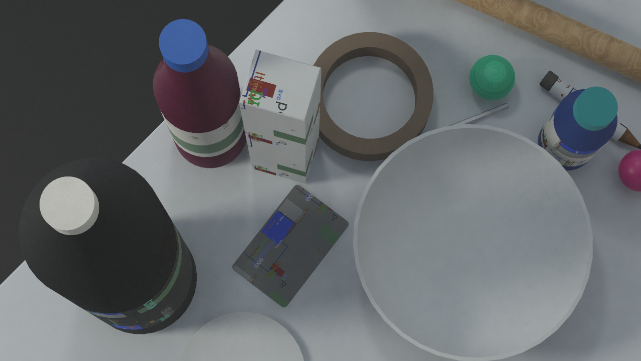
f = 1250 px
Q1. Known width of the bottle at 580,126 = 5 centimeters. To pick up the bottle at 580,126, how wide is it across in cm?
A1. 5 centimeters

